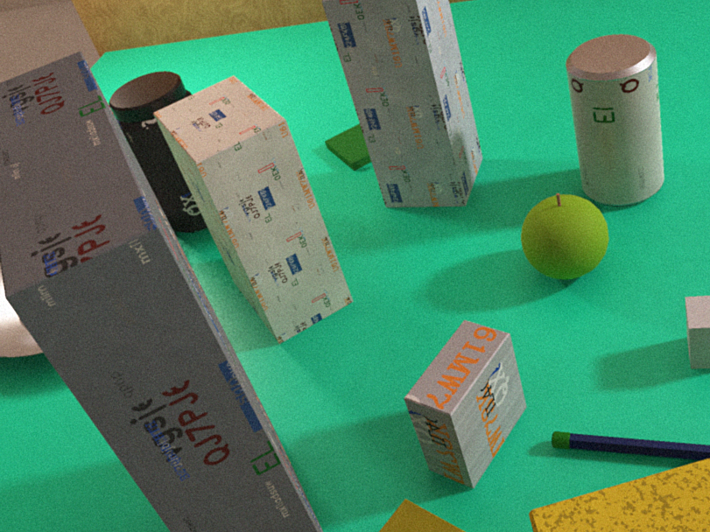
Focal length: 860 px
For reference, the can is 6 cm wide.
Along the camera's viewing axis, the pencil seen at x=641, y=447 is 47 cm out.
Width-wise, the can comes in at 6 cm.
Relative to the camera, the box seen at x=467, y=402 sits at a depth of 46 cm.
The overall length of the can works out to 12 cm.
